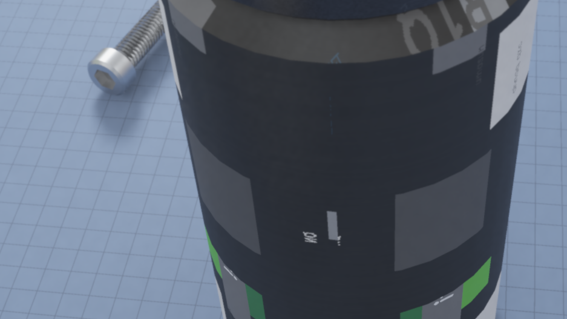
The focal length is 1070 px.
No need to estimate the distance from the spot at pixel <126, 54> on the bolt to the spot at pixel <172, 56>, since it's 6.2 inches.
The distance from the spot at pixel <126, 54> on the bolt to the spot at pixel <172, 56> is 6.2 inches.
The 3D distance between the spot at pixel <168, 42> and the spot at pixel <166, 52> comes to 6.8 inches.
